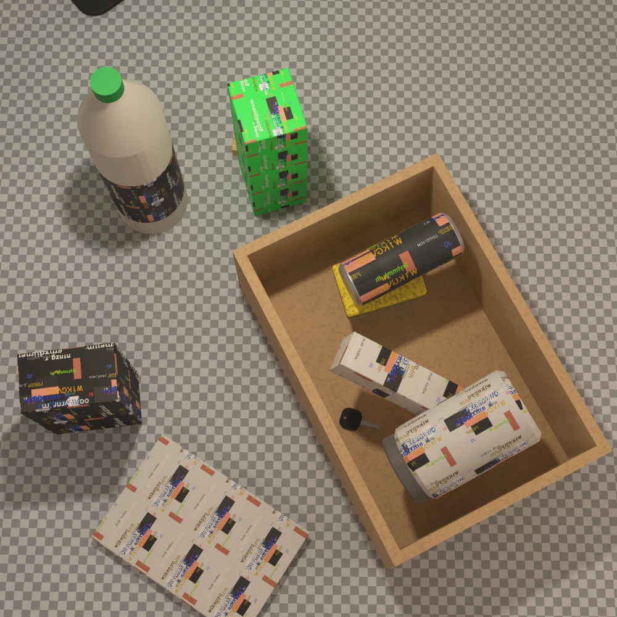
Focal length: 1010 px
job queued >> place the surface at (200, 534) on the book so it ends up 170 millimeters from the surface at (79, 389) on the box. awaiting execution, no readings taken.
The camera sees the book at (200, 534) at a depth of 1136 millimeters.
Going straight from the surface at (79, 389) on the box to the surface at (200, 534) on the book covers 230 millimeters.
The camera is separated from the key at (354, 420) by 1178 millimeters.
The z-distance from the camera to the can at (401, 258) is 1091 millimeters.
